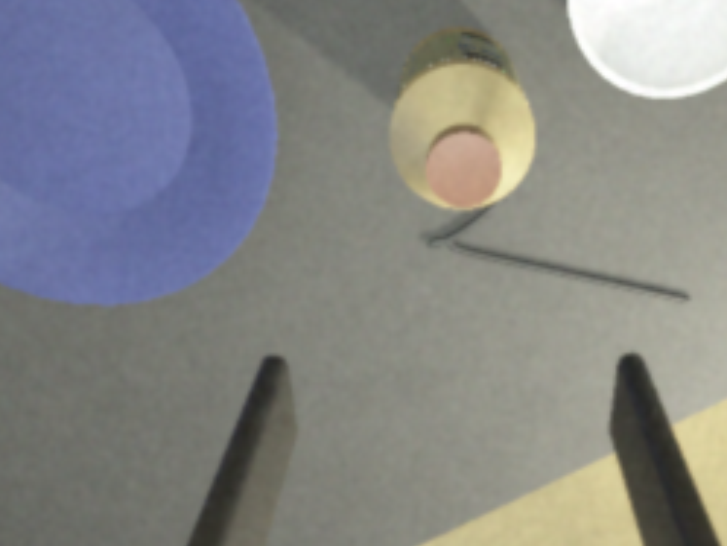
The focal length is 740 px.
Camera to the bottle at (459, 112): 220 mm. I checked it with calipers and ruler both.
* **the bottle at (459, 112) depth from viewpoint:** 220 mm
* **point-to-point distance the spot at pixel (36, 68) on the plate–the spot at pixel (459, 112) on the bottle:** 179 mm
